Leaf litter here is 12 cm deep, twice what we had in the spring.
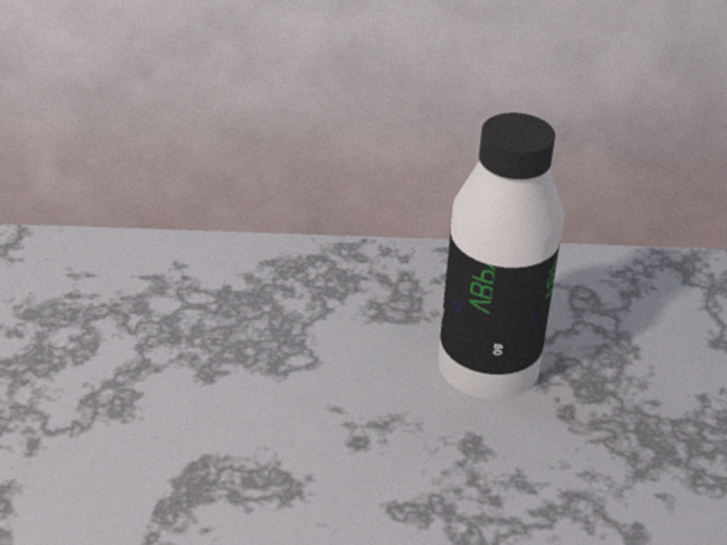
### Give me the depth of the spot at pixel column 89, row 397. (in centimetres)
~61.1 cm

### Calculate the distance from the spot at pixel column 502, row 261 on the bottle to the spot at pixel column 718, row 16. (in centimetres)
~23.4 cm

